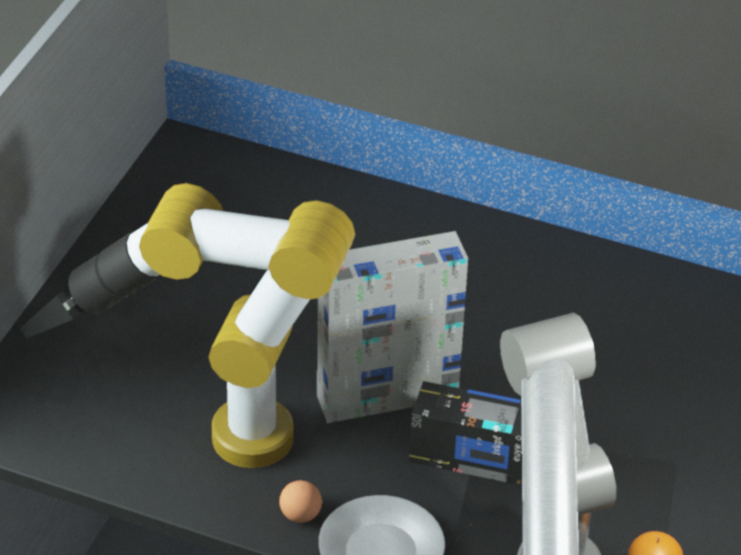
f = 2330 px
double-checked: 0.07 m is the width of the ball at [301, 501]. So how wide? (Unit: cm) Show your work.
Actual size = 7.0 cm (as stated)
Answer: 7.0 cm
